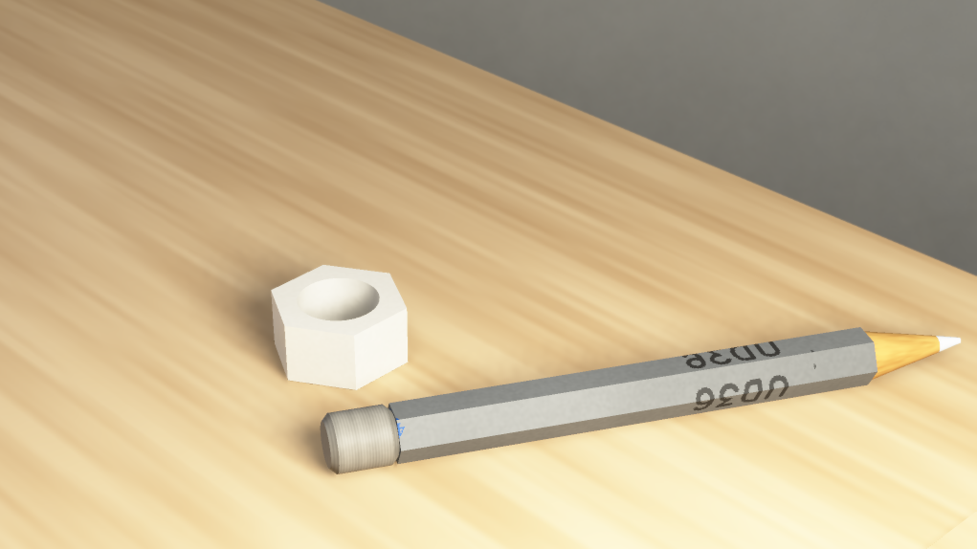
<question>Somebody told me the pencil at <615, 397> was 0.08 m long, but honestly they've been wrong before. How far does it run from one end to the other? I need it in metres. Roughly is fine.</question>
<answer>Approximately 0.1 m.</answer>
